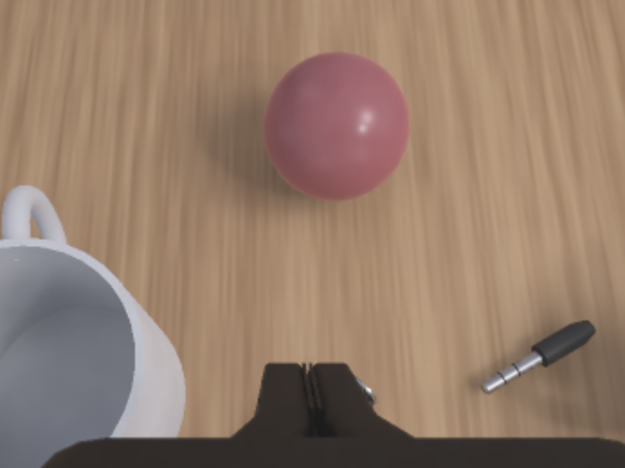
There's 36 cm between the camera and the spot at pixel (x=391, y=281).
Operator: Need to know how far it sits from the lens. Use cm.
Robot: 36 centimetres
